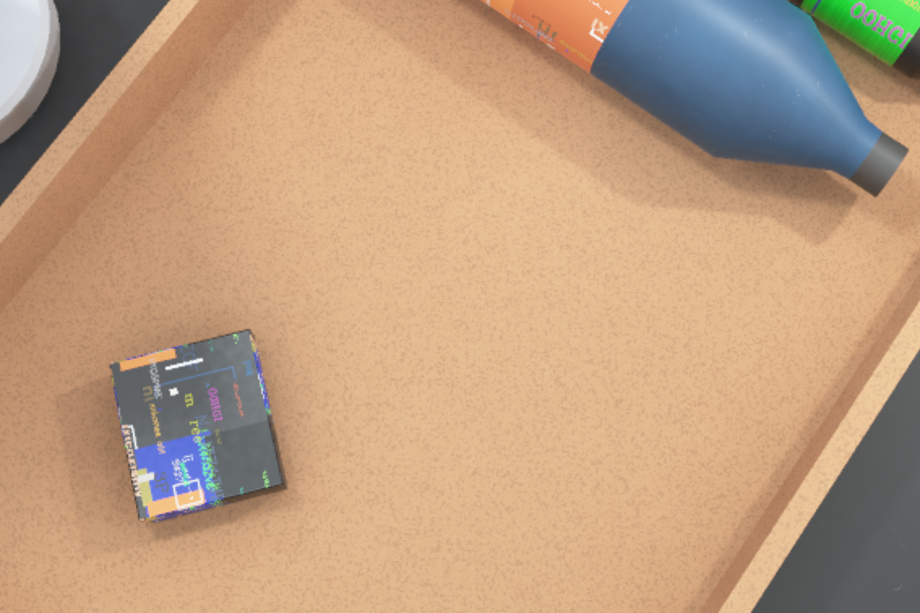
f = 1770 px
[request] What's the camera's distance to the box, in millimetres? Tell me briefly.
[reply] Approximately 875 mm.
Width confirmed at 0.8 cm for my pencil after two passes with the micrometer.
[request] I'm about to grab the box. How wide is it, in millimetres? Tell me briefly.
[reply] I'd put it at 72 mm.
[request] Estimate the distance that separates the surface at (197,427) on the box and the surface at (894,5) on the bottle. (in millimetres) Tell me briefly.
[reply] Roughly 415 mm.
